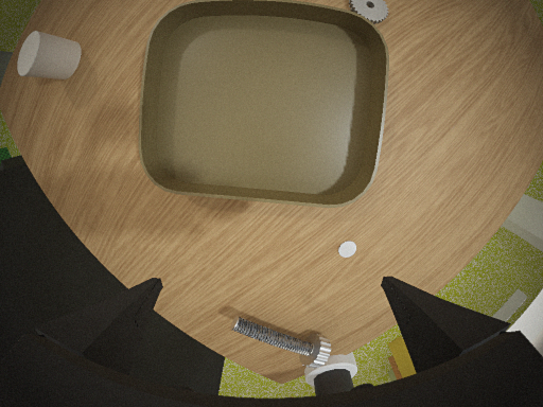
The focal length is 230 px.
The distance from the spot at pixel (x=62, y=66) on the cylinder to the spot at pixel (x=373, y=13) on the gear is 32.6 cm.
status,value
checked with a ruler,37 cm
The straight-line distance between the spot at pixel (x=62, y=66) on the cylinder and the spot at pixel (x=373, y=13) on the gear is 37 cm.
